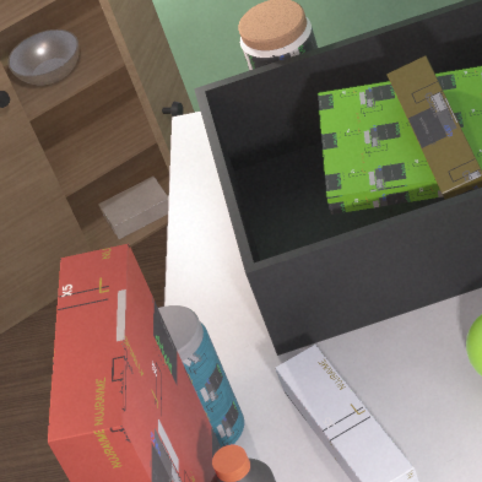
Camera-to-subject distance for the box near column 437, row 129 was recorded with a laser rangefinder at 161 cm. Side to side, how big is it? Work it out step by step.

Distance from the camera ≈ 161.0 cm, as given
Endpoints: (417, 139), (457, 120)
Apparent size = sqrt((457 - 417)^2 + (139 - 120)^2) = 44 px
Focal length ≈ 1630 px
Physical size = distance from the camera * apparent size / focal length = 161.0 * 44 / 1630 = 4.3 cm
